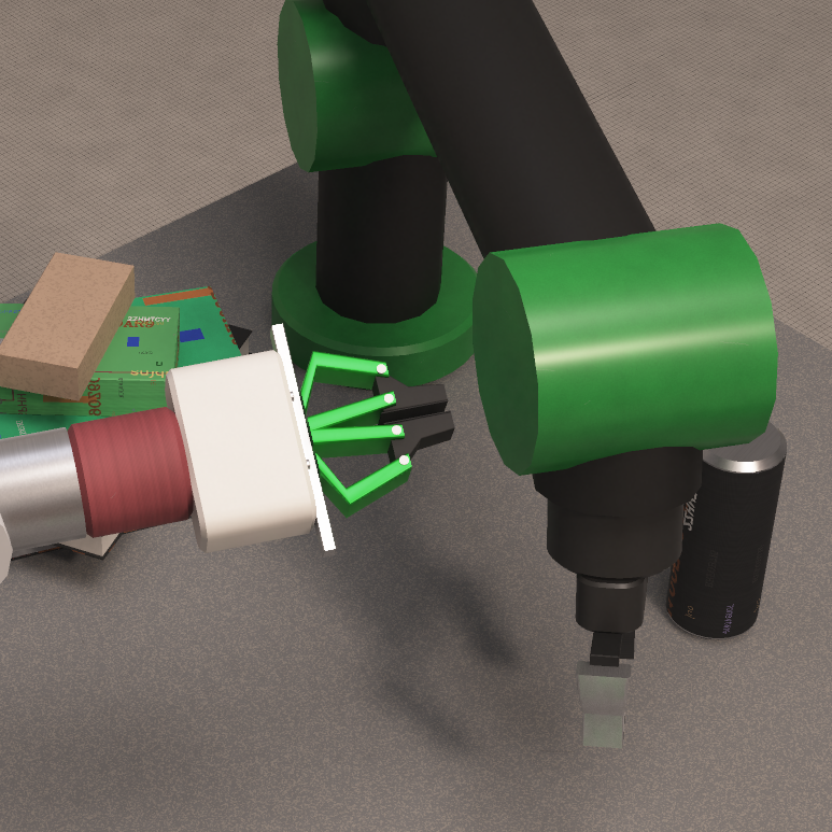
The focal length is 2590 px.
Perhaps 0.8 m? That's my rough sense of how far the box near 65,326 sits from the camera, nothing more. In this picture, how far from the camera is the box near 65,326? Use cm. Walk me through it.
Physical size ≈ 5.6 cm
Edges: (25, 304), (106, 348)
Apparent size = √((106 - 25)² + (348 - 304)²) = 92 px
Depth = focal length · physical size / apparent size = 2590 · 5.6 / 92 = 157.7 cm
